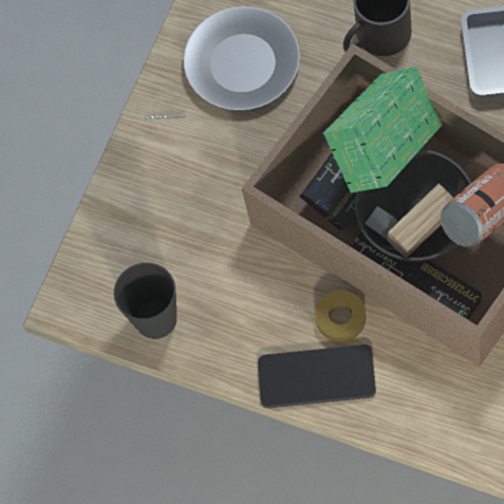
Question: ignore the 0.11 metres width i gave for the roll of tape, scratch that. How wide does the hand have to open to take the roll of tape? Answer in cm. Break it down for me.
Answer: Distance ≈ 279.3 cm
Edges: (315, 316), (365, 316)
Apparent span = 365 - 315 = 50 px
Focal length ≈ 2070 px
Physical span = distance * apparent span / focal length = 279.3 * 50 / 2070 = 6.7 cm
